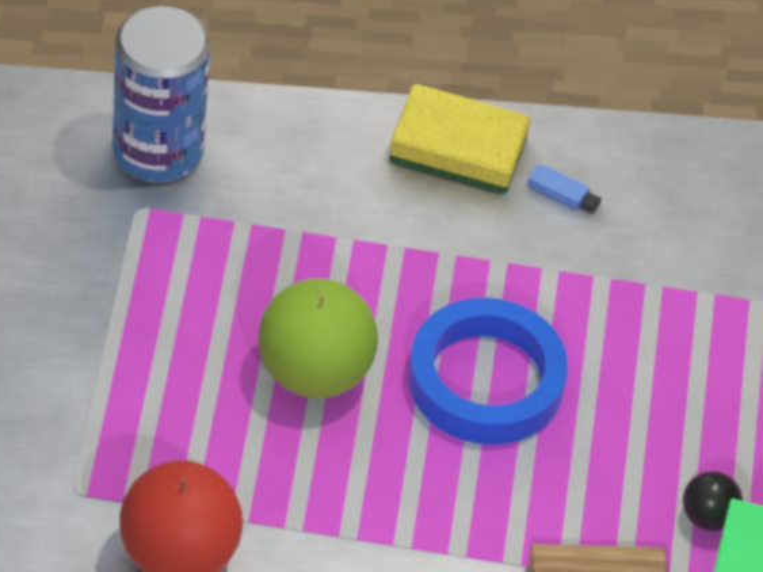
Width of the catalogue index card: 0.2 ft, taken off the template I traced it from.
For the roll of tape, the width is 0.3 ft.
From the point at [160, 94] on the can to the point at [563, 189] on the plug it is 1 ft.
